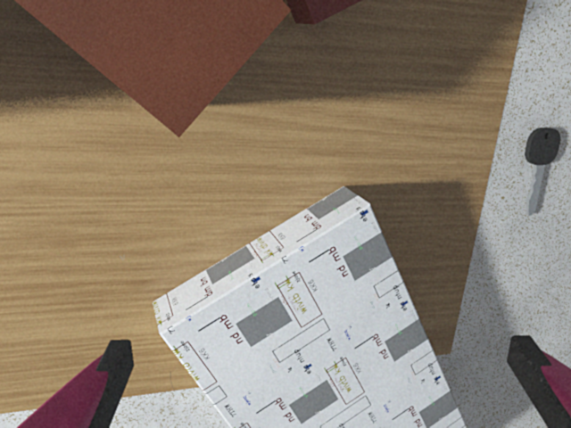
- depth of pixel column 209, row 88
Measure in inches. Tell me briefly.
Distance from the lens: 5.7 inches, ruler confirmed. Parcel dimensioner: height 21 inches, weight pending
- 5.7 inches.
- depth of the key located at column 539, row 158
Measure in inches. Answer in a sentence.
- The depth is 9.9 inches.
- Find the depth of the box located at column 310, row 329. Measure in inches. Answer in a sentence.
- It's 8.4 inches away.
